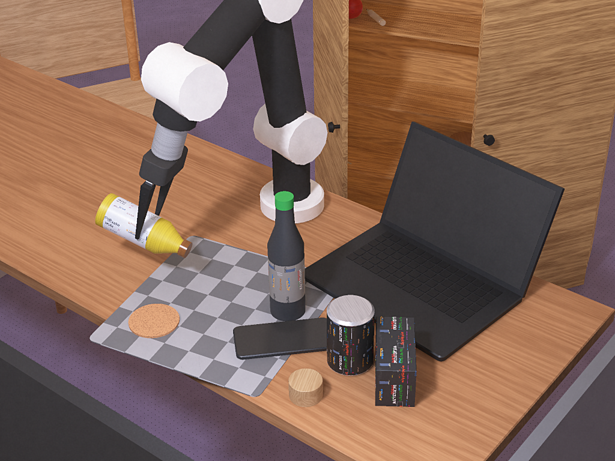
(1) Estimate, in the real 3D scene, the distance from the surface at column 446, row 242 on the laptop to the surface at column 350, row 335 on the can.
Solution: 0.36 meters.
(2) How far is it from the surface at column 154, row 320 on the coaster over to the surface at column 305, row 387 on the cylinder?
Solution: 0.32 meters.
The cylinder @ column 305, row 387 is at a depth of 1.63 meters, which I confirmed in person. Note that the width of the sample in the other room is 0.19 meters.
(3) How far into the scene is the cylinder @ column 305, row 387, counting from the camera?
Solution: 1.63 meters.
